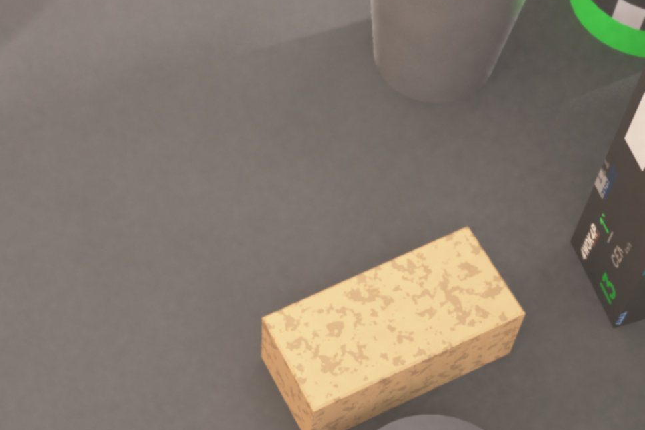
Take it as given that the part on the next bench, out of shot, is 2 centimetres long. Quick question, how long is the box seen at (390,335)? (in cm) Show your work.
Distance from the camera ≈ 42.7 cm
Edges: (277, 386), (503, 280)
Span in the image = √((503 − 277)² + (386 − 280)²) = 250 px
Focal length ≈ 1330 px
Actual span = distance from the camera × span in the image / focal length = 42.7 × 250 / 1330 = 8.0 cm
